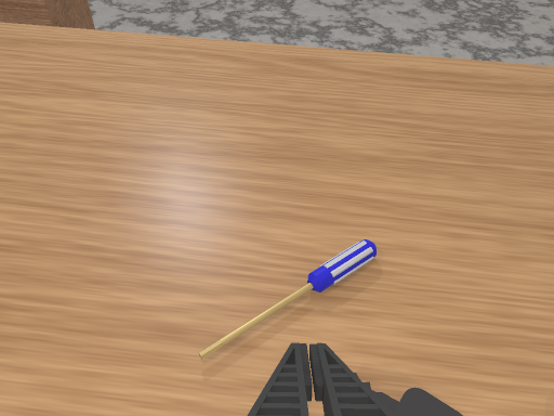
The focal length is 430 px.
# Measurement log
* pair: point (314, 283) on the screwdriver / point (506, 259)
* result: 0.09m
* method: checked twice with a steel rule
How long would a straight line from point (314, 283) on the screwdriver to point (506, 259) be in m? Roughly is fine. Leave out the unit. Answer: 0.09
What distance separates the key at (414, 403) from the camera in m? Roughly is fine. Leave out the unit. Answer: 0.14
